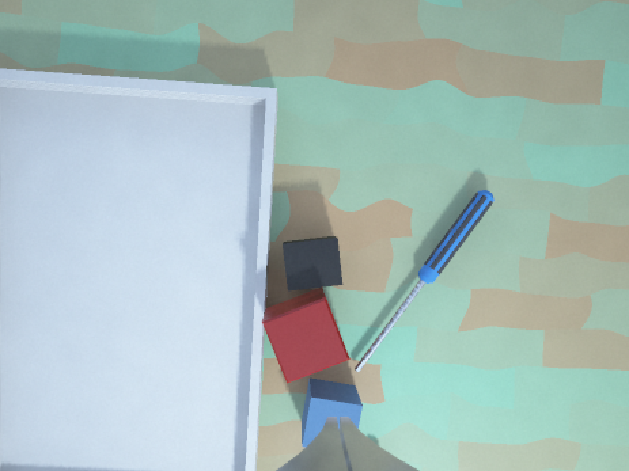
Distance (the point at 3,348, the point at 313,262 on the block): 231 mm
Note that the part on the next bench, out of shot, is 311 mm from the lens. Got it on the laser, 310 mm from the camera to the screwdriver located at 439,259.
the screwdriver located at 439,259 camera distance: 310 mm
